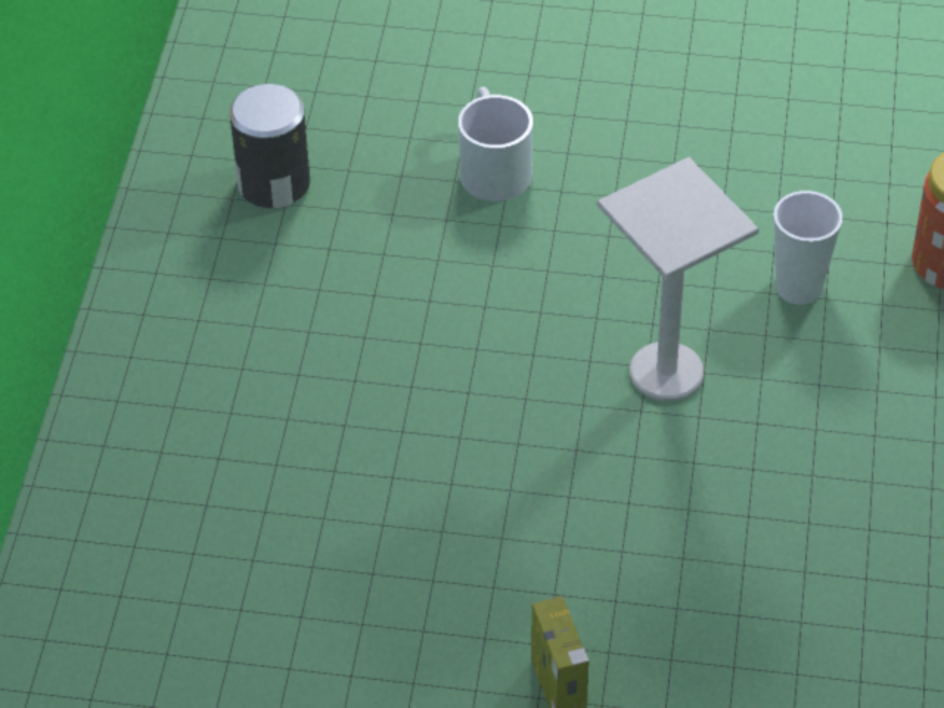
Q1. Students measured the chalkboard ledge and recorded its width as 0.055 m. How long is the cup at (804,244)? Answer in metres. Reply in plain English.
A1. Along its longest axis, the cup at (804,244) measures 0.11 m.

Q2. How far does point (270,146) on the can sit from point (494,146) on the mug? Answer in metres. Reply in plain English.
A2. The Euclidean distance from point (494,146) on the mug to point (270,146) on the can measures 0.22 m.

